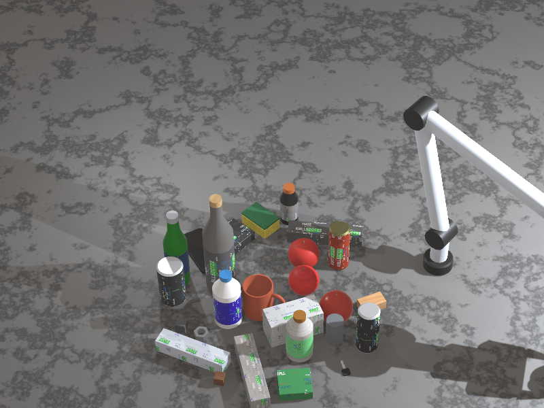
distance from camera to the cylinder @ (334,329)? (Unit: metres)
2.81 m
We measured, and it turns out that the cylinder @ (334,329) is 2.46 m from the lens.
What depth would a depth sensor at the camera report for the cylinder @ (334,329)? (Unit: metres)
2.46 m
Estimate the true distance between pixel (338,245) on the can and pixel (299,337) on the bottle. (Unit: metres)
0.27 m
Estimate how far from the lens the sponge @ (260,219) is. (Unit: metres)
2.71 m
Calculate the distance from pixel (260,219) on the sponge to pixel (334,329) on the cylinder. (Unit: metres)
0.37 m
